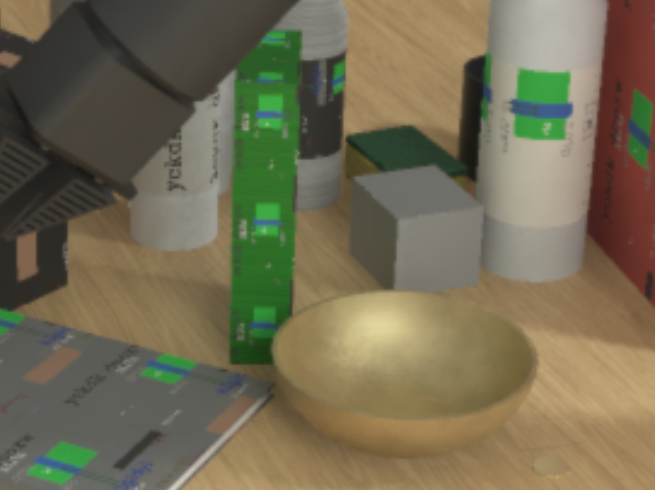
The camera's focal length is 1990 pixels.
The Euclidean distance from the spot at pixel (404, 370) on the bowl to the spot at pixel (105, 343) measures 7.2 inches.
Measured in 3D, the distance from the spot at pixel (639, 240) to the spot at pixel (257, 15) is 21.6 inches.
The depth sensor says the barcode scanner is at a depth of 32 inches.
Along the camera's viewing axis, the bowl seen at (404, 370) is 47 inches out.
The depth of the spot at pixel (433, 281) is 51.3 inches.
